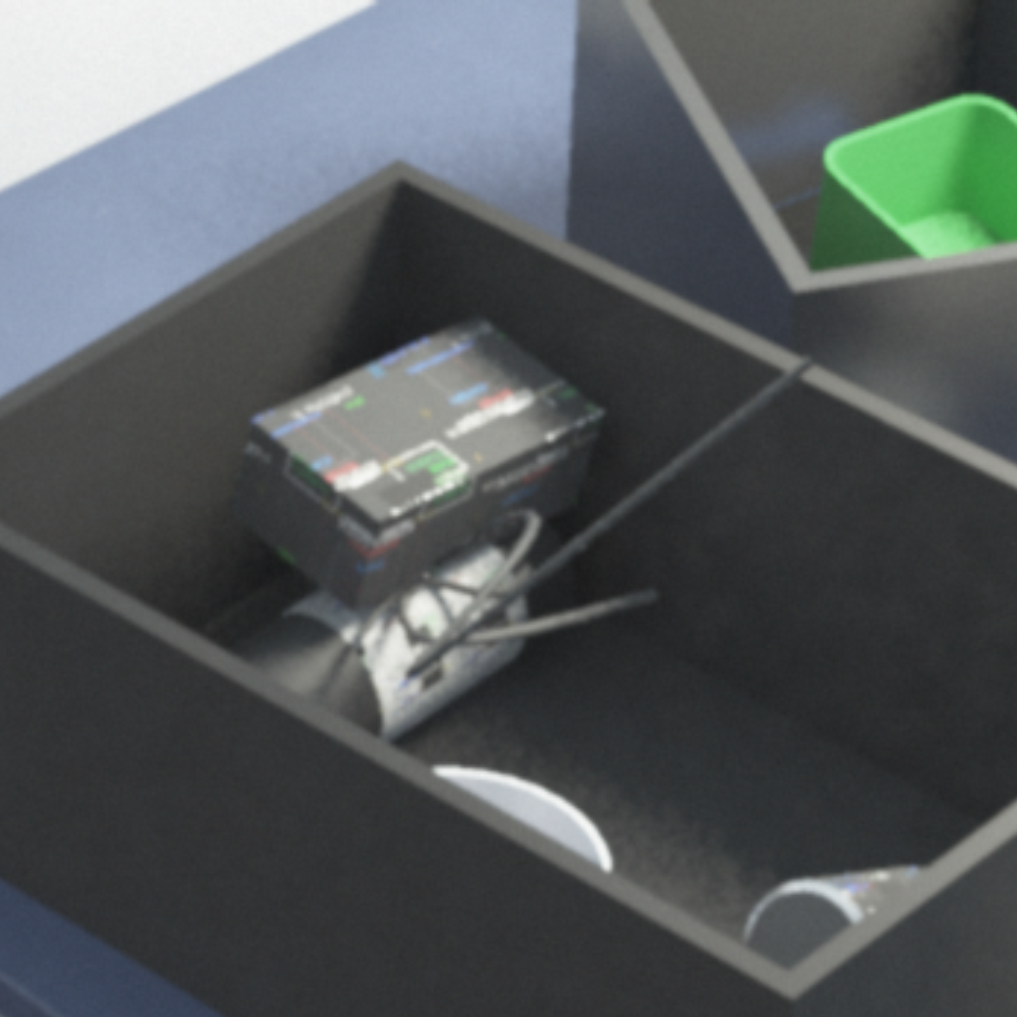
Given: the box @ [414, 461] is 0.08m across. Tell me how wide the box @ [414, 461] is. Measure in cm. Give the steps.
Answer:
True span ≈ 8.0 cm (from the question)
No estimate is needed, so the answer is 8.0 cm.
